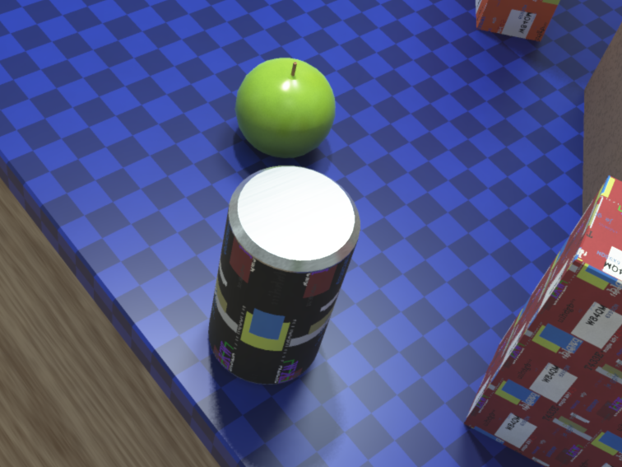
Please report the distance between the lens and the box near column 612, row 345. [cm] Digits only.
44.8
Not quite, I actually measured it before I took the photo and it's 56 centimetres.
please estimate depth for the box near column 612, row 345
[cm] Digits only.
56
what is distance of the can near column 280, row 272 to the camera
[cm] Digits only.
56.6
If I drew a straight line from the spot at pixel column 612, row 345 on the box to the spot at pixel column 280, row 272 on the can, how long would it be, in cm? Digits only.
20.2
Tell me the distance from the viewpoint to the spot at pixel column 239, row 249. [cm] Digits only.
57.4
